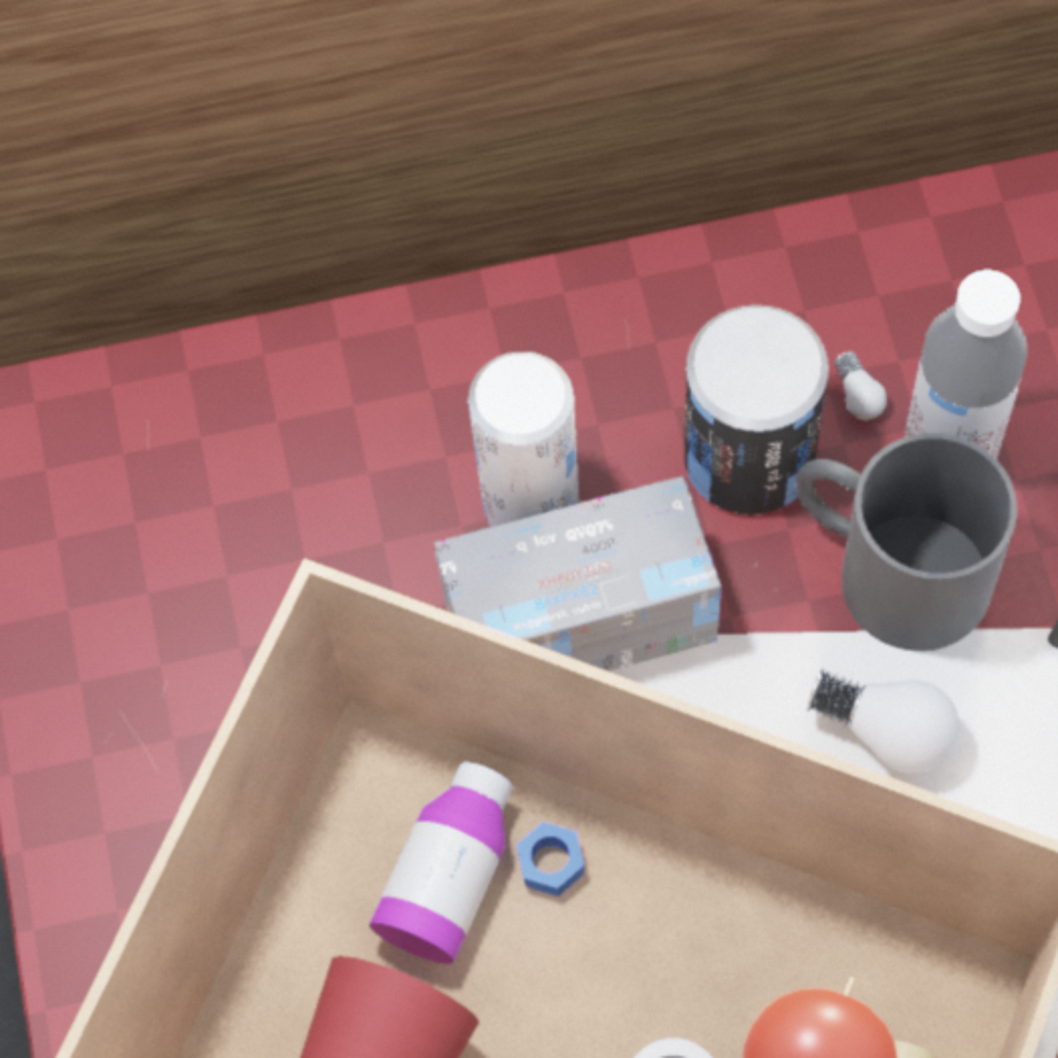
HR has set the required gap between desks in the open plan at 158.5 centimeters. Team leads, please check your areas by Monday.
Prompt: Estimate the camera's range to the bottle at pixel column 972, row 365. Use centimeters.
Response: 124 cm

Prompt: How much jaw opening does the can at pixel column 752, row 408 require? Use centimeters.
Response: 7 cm

